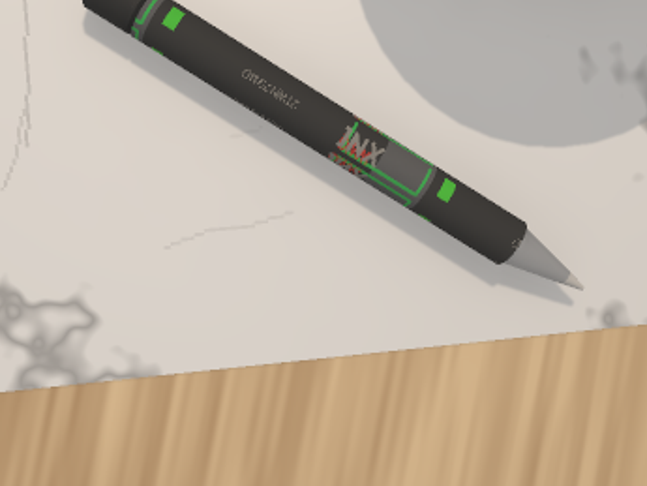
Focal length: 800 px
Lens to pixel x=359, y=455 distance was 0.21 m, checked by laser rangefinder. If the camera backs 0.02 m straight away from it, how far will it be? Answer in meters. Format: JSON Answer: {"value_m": 0.23}
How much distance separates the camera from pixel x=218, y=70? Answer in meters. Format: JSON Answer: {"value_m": 0.192}
